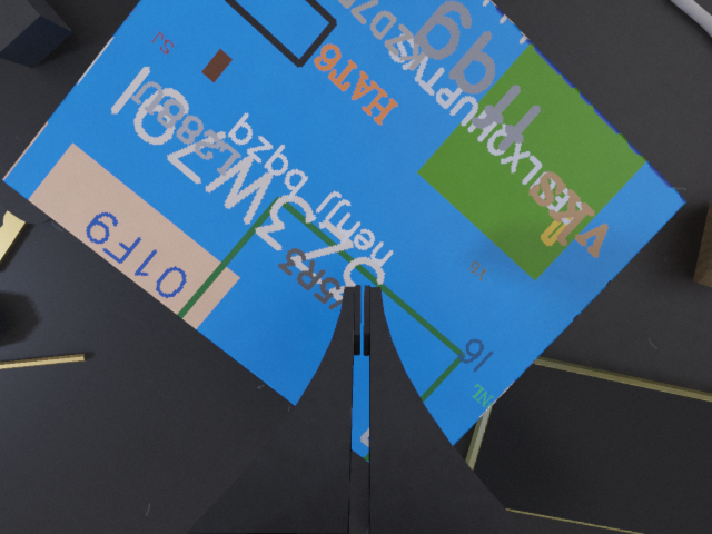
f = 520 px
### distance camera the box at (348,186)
roughly 0.15 metres

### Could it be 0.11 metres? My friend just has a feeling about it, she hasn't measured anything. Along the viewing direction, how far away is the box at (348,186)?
roughly 0.15 metres

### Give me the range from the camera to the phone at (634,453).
roughly 0.23 metres

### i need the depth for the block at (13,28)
roughly 0.18 metres

